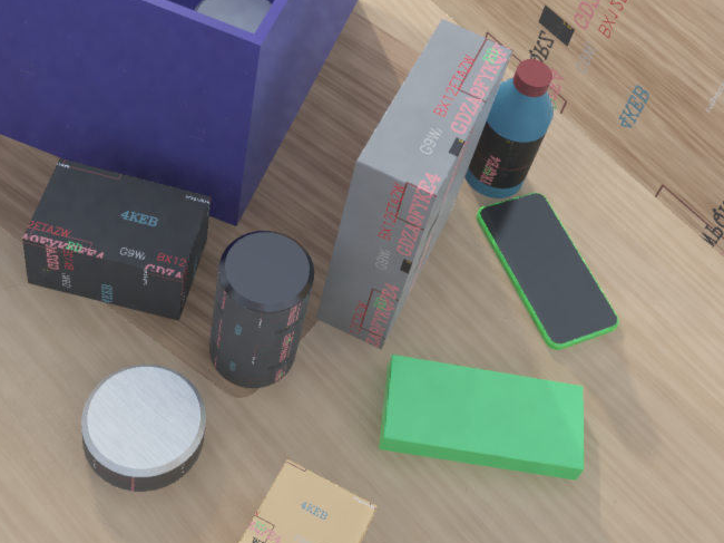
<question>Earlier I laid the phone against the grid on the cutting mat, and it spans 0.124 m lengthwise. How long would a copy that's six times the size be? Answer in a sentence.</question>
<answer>That comes to 0.744 m.</answer>
